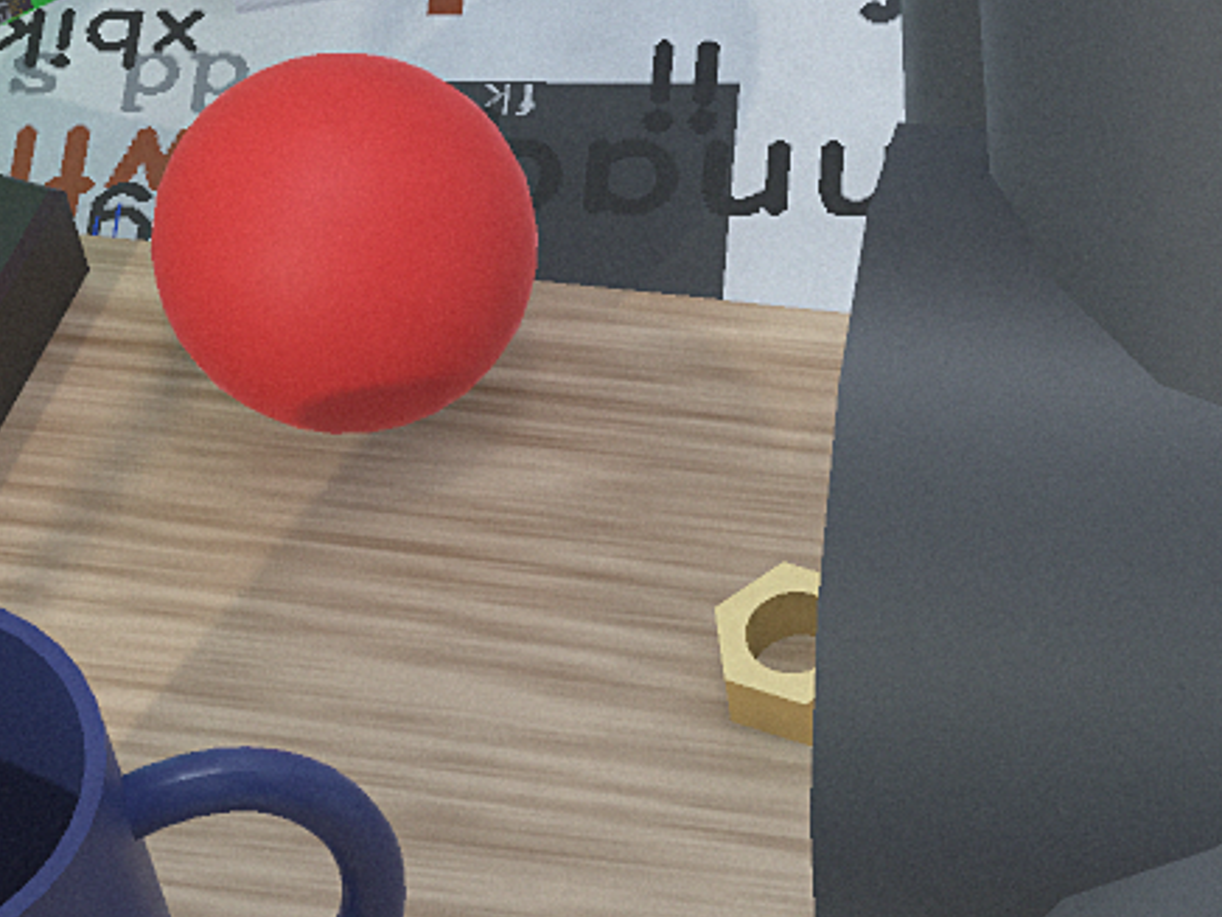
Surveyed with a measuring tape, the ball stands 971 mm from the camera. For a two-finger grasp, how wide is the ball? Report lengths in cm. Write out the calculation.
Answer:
Distance = 97.1 cm, as given
Edges: (152, 243), (536, 243)
Span in the image = 536 - 152 = 384 px
Focal length: about 4950 px
Actual span = distance * span in the image / focal length = 97.1 * 384 / 4950 = 7.5 cm
